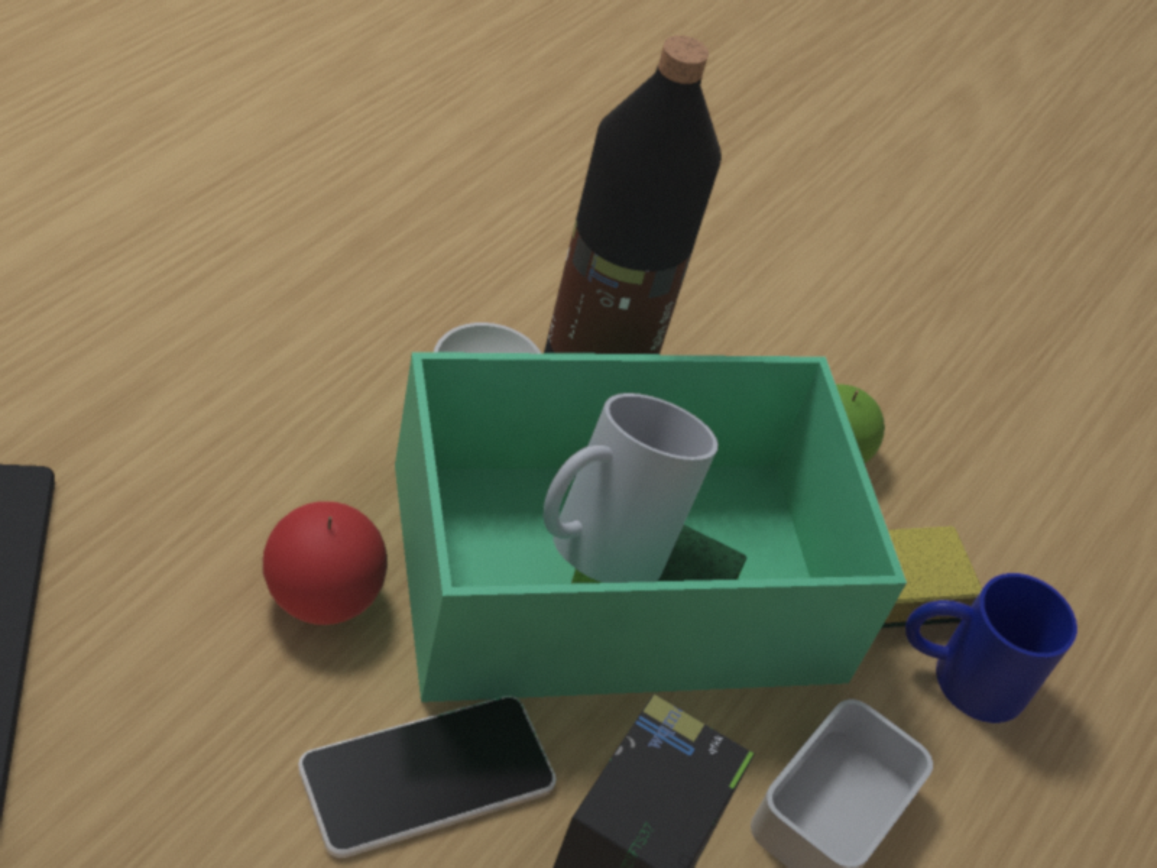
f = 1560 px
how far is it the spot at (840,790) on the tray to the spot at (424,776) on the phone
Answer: 27.5 centimetres
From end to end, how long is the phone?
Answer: 14.9 centimetres
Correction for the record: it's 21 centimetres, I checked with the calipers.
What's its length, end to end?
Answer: 21 centimetres
